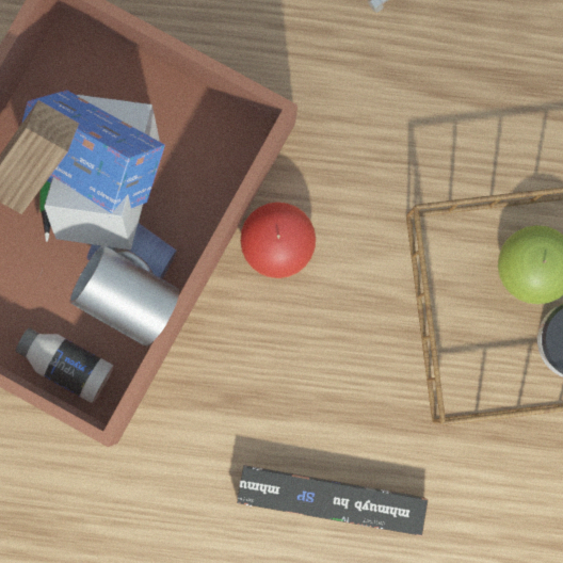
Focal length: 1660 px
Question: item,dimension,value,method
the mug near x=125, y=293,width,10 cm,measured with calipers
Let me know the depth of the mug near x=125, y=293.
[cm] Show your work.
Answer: True size ≈ 10.0 cm (as stated)
Edges: (108, 325), (144, 262)
Size in the image = √((144 - 108)² + (325 - 262)²) = 73 px
Distance = focal length × true size / size in the image = 1660 × 10.0 / 73 = 227.4 cm
